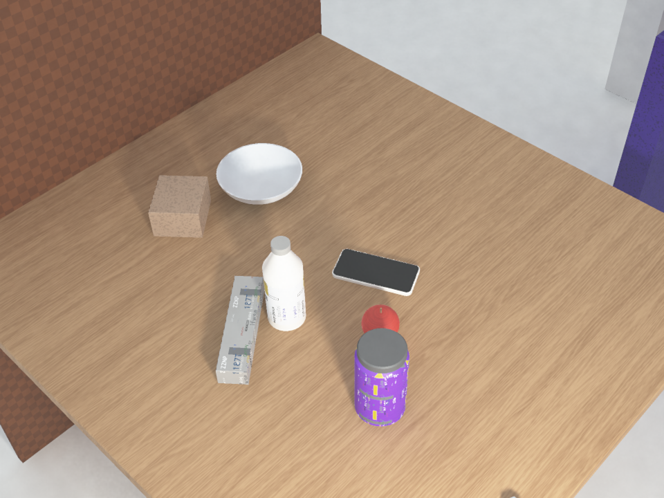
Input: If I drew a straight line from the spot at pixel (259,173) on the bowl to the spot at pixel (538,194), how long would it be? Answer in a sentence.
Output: They're about 0.54 m apart.
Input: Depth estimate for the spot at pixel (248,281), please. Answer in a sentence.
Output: Its depth is about 1.47 m.
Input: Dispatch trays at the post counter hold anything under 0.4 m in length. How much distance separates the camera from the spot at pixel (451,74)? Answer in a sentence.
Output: The depth is 3.08 m.
